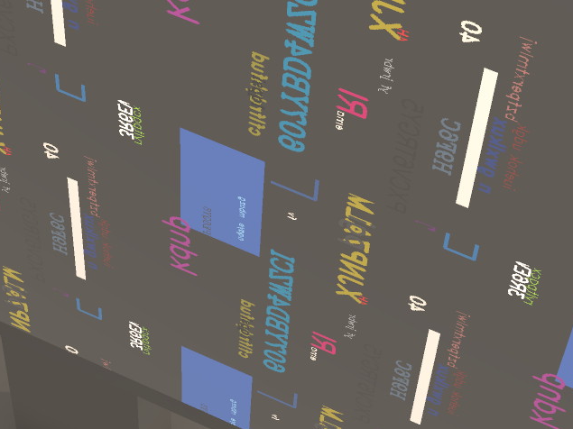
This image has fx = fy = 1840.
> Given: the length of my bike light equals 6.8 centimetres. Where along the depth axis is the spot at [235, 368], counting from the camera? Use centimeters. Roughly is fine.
57
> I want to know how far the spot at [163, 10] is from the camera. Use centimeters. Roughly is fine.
45
